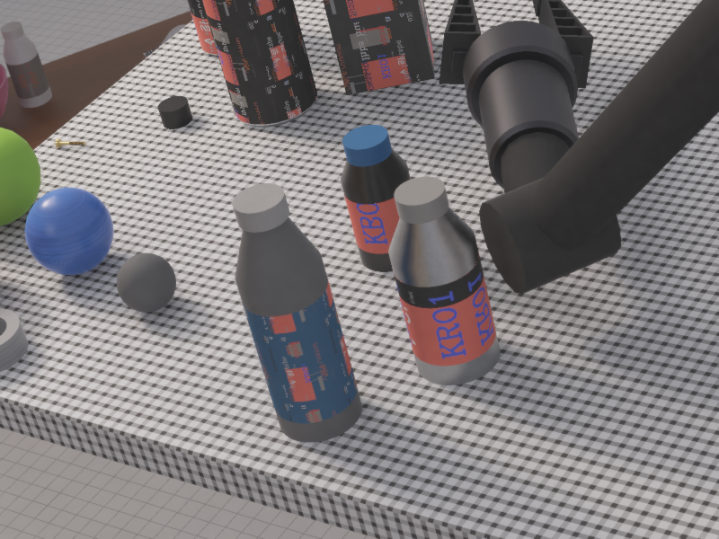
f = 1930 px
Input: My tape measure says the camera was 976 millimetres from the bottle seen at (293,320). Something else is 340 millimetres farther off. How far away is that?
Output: 1316 millimetres
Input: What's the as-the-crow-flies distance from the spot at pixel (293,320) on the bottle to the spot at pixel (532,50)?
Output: about 252 millimetres
